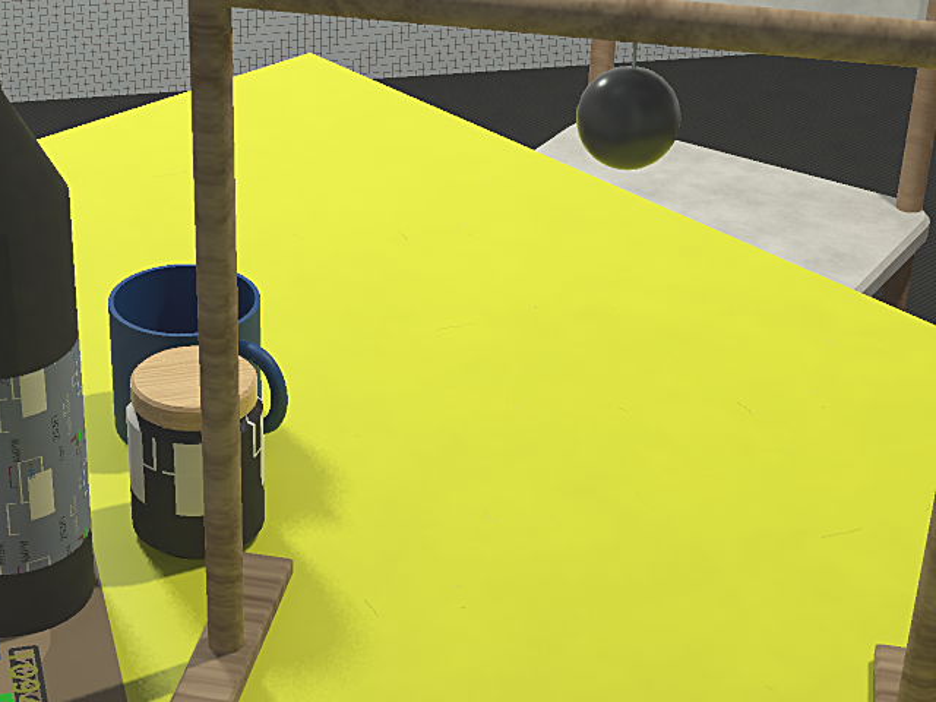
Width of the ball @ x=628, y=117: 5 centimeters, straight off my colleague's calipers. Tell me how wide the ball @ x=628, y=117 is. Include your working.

Real span = 5.0 cm, as given
There's nothing to calculate: the width is 5.0 cm.
